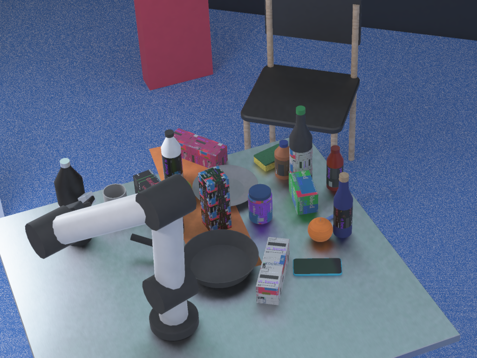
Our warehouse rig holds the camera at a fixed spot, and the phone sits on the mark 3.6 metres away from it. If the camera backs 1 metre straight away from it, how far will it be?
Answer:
4.6 metres
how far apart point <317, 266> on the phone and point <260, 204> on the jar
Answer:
0.3 metres
